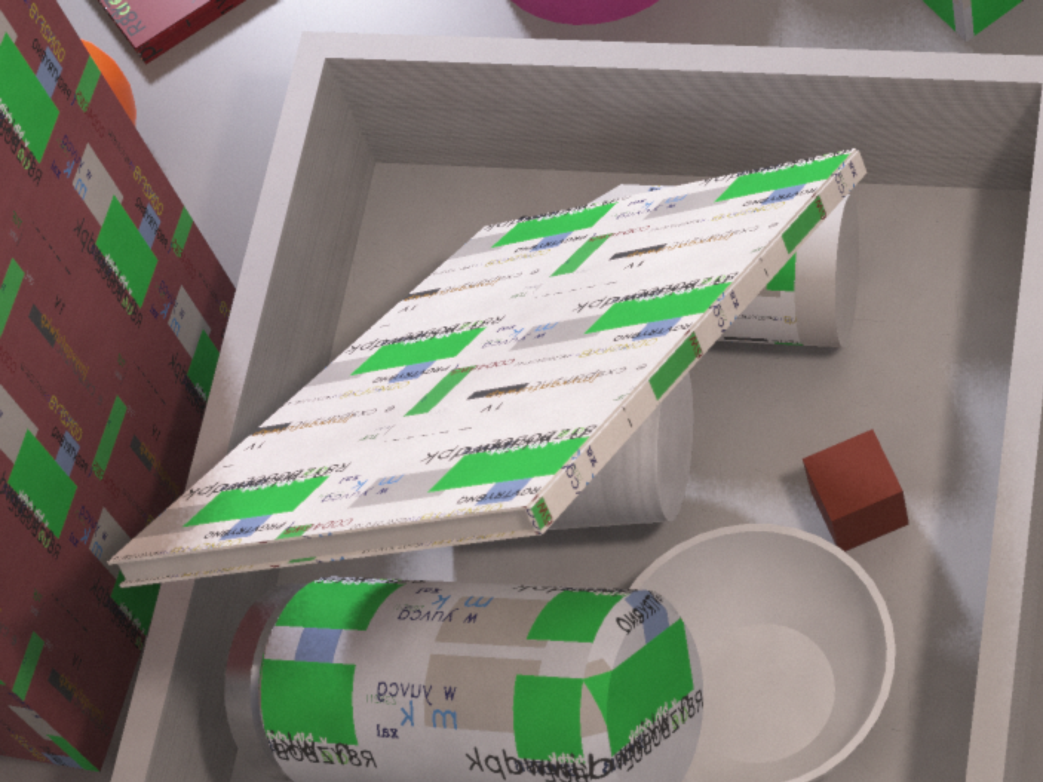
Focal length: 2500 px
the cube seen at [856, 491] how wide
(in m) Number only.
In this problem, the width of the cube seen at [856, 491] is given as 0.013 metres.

0.013

